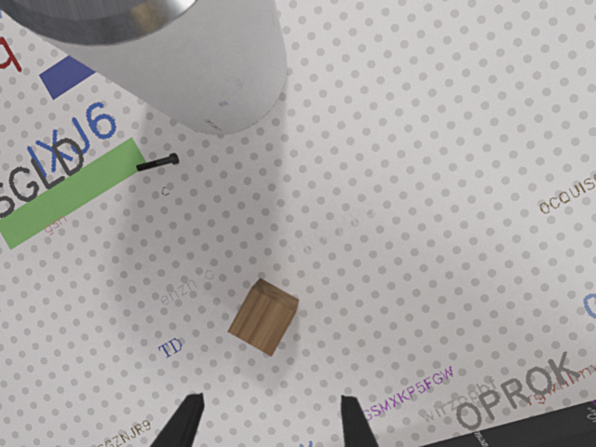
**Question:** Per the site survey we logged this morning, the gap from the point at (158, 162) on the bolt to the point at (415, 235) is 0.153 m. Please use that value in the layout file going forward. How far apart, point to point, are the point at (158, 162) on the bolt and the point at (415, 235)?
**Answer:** 0.153 m.

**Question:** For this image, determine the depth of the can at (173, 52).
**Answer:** 0.102 m.

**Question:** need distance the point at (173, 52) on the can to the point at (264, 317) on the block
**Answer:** 0.126 m.

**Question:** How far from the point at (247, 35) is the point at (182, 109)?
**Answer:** 0.045 m.

